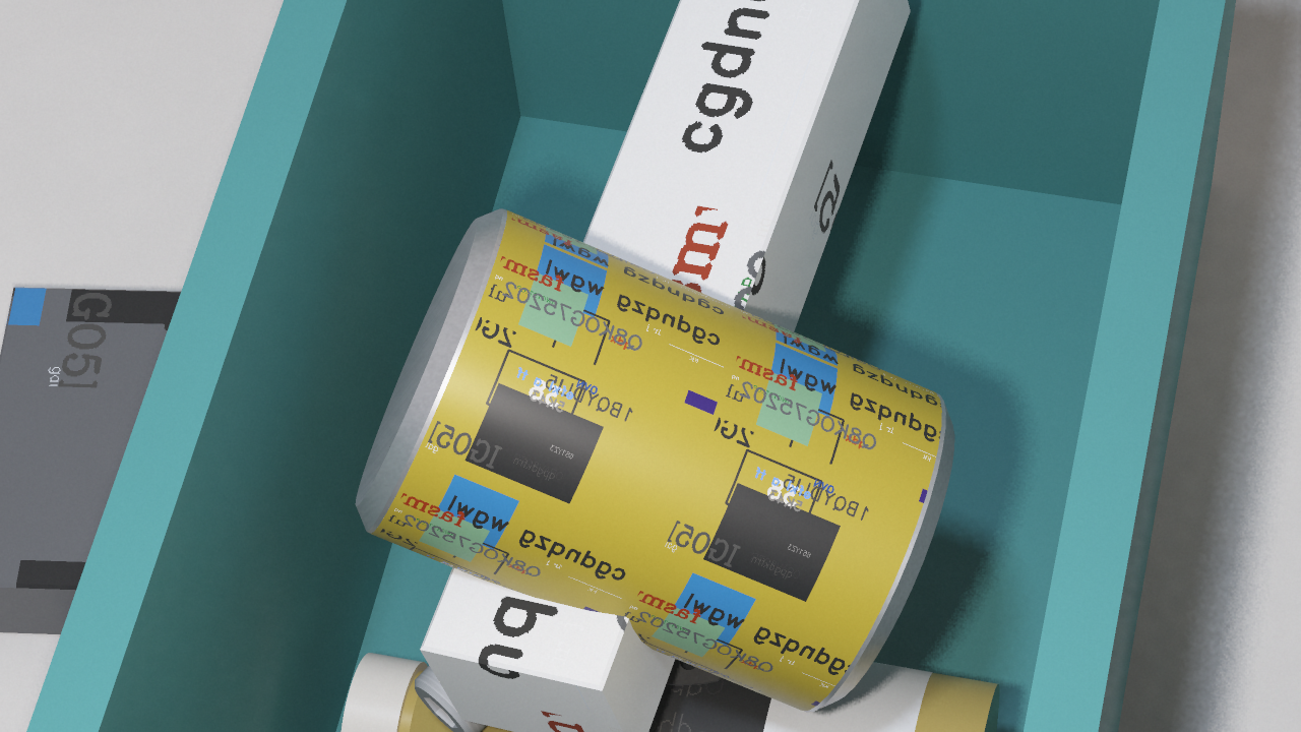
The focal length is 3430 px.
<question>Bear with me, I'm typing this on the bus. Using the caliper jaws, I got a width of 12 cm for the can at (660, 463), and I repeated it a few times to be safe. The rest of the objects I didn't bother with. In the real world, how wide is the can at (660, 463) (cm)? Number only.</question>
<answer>12</answer>
